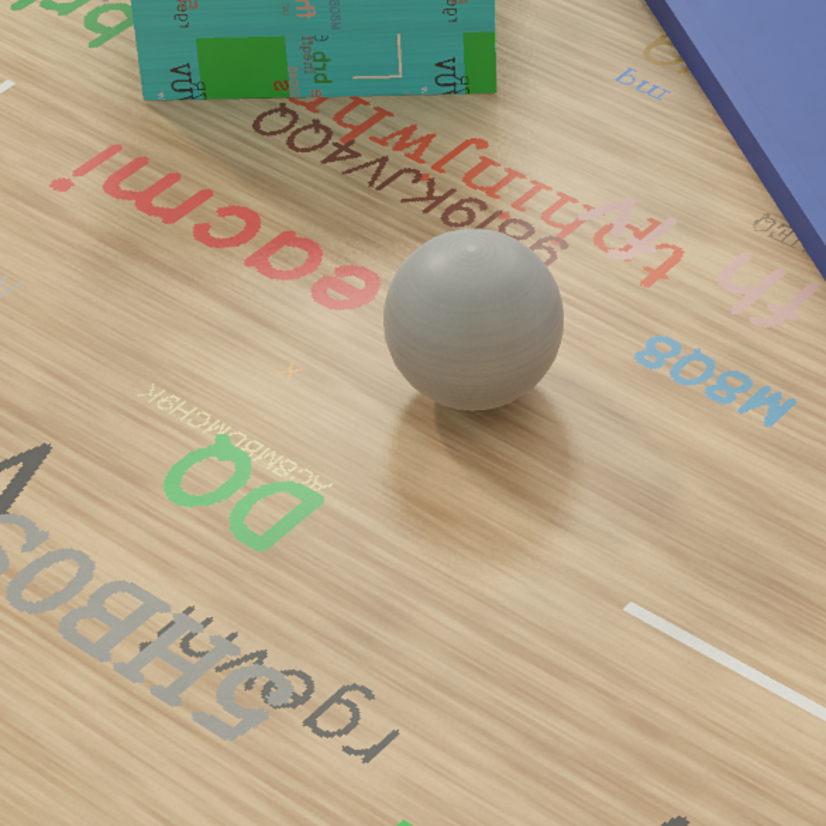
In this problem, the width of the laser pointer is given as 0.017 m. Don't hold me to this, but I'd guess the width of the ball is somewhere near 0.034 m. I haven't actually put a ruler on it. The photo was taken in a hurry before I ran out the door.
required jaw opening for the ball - 0.042 m
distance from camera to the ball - 0.63 m
